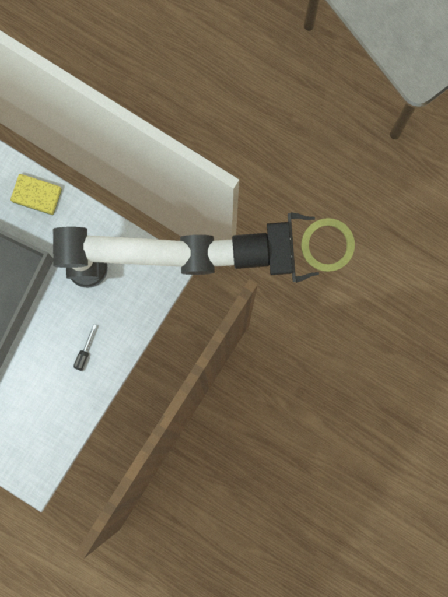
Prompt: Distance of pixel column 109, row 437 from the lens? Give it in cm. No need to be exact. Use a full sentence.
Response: The depth at pixel column 109, row 437 is 434 cm.

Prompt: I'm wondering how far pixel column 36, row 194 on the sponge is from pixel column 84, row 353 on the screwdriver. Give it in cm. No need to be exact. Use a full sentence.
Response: Between pixel column 84, row 353 on the screwdriver and pixel column 36, row 194 on the sponge, the distance is 35 cm.

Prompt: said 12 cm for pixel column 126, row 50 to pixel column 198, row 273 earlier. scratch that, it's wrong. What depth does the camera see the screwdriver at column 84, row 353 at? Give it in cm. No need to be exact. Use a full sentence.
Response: The depth of the screwdriver at column 84, row 353 is 344 cm.

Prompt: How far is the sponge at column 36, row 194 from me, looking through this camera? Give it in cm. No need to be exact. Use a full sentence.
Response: The depth of the sponge at column 36, row 194 is 346 cm.

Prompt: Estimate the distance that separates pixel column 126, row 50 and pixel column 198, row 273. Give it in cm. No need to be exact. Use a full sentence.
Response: Pixel column 126, row 50 and pixel column 198, row 273 are 142 cm apart.

